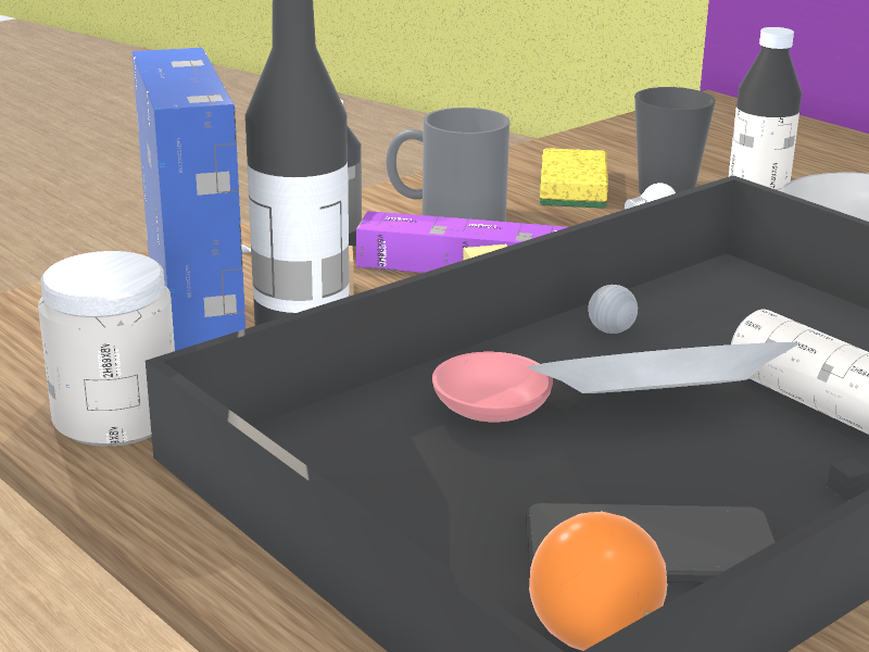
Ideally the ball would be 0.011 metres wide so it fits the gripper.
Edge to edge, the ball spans 0.039 metres.
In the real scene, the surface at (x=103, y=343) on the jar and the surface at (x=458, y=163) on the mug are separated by 0.468 metres, point to point.
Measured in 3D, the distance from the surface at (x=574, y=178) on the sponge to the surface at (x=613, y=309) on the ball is 0.317 metres.
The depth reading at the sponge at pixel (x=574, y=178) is 1.389 metres.
